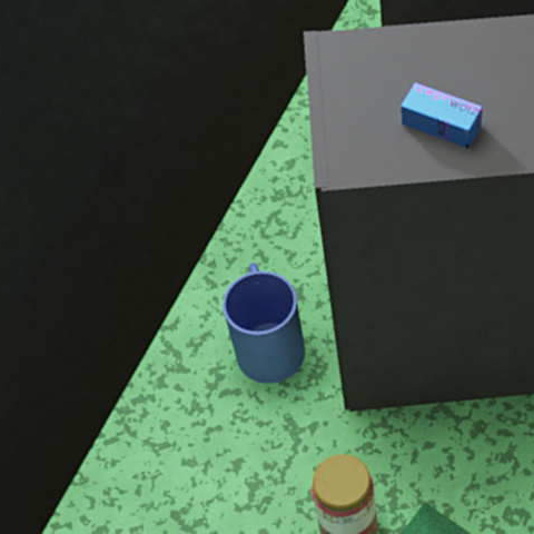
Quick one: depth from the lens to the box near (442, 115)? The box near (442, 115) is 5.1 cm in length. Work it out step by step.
Real span ≈ 5.1 cm (from the question)
Edges: (403, 101), (479, 129)
Apparent span = √((479 − 403)² + (129 − 101)²) = 81 px
Focal length ≈ 1350 px
Distance = focal length × real span / apparent span = 1350 × 5.1 / 81 = 85.0 cm
